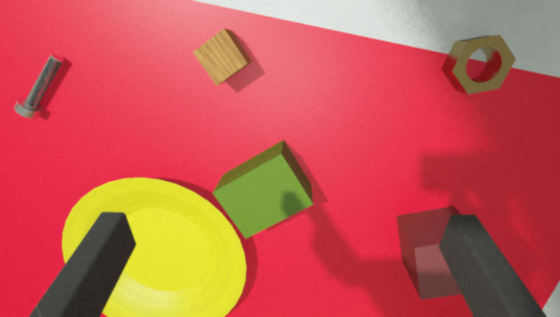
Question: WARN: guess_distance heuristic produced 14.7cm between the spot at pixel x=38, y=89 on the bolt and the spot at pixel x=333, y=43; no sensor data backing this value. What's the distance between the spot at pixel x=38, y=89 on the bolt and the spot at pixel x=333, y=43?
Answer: ~20.5cm

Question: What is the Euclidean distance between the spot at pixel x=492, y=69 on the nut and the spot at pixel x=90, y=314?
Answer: ~24cm

